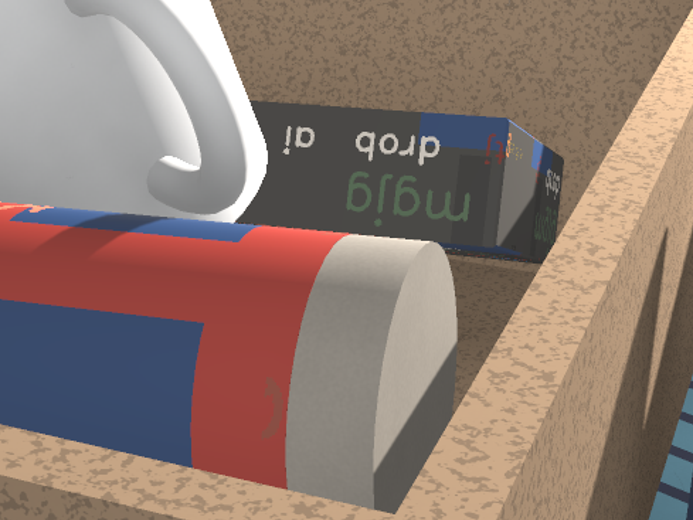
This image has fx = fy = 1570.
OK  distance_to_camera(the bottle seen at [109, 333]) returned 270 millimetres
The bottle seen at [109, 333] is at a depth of 270 millimetres.
